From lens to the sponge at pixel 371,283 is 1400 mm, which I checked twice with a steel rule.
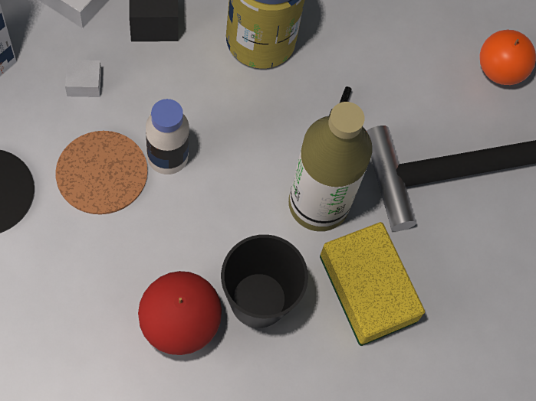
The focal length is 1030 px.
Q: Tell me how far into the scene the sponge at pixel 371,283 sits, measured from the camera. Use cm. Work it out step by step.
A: Depth = 140.0 cm (your figure)
So the depth is 140.0 cm.
